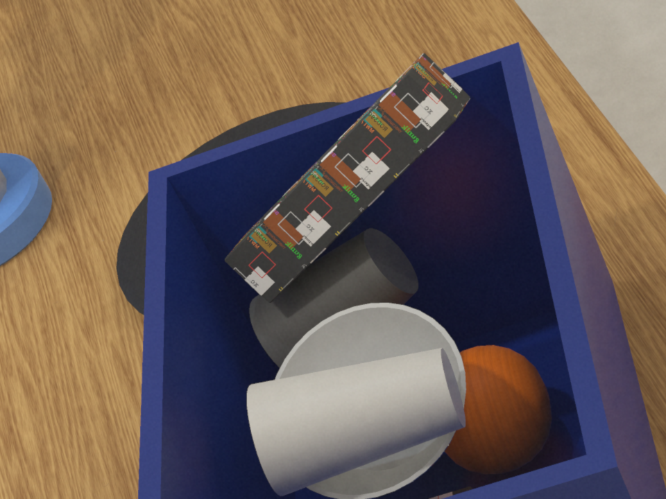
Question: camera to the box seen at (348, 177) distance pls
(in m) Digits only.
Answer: 1.22

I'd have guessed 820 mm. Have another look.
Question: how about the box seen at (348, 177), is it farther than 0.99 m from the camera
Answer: Yes

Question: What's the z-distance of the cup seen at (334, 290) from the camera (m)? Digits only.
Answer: 1.26

